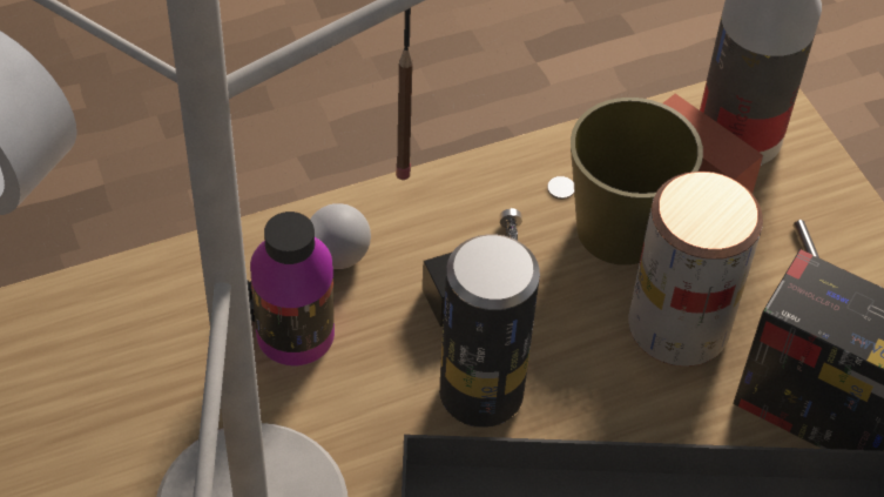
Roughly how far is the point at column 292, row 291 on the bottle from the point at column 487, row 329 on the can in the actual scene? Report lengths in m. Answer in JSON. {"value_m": 0.13}
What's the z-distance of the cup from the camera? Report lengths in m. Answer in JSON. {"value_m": 1.11}
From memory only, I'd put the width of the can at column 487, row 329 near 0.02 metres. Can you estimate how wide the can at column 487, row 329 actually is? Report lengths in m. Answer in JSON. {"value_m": 0.05}
